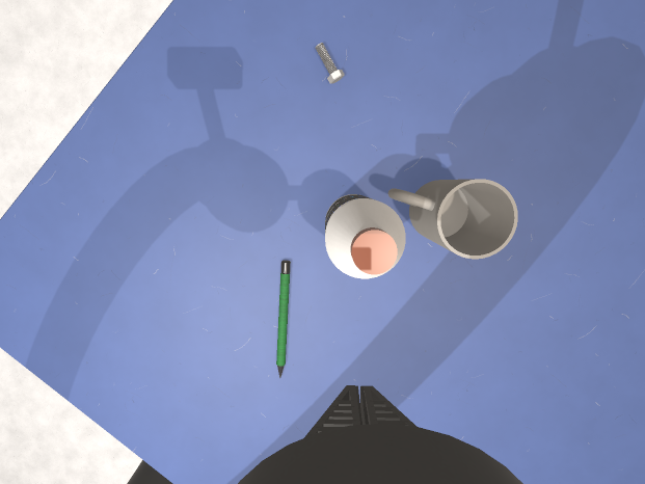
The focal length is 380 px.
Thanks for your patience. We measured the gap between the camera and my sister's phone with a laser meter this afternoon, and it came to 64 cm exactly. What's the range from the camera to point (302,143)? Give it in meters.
~0.424 m.
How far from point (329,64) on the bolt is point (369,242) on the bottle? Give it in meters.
~0.241 m.
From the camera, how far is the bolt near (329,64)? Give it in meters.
~0.401 m.
